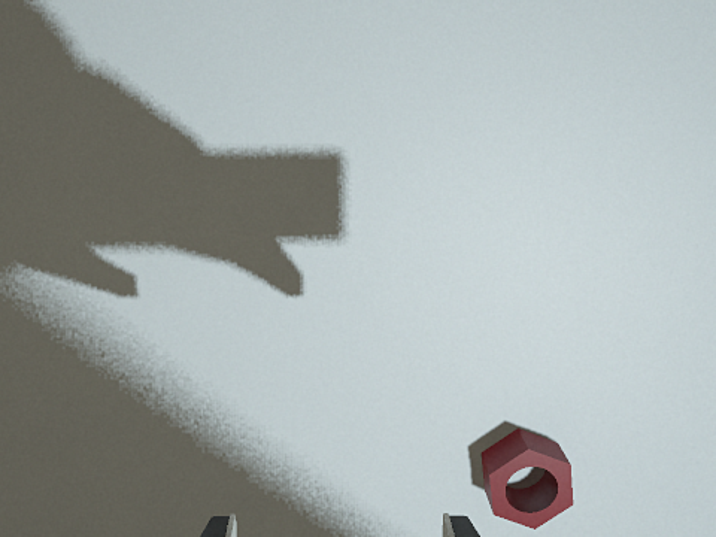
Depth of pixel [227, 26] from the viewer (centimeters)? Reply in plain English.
Measured from the camera, pixel [227, 26] is 20.1 cm away.
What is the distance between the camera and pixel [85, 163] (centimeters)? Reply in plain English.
The range from the camera to pixel [85, 163] is 21 cm.
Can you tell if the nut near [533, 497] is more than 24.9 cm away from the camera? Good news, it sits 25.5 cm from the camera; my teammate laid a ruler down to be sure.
yes
